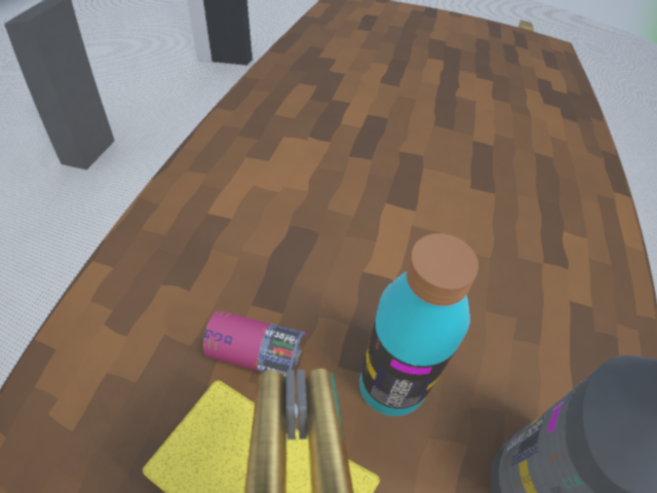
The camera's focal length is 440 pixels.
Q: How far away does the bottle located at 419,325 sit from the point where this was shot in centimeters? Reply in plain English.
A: That's 19.3 cm.
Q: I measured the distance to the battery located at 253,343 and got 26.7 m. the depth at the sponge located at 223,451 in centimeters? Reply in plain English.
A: Maybe 22.2 cm.
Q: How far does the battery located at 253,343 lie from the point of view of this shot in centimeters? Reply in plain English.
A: That 26.7 m doesn't fit this picture. I'd estimate 26.7 cm.
